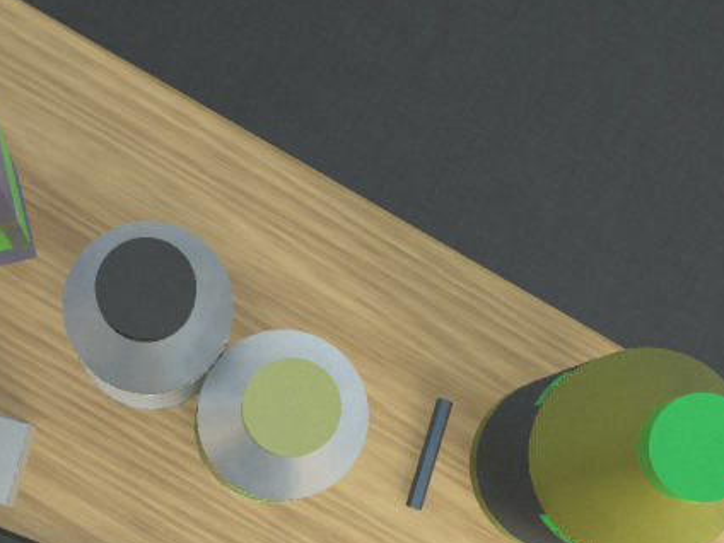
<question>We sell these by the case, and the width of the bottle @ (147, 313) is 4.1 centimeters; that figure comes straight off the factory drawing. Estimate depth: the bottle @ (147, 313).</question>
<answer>41.1 centimeters</answer>
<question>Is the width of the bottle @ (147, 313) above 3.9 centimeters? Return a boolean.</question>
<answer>true</answer>
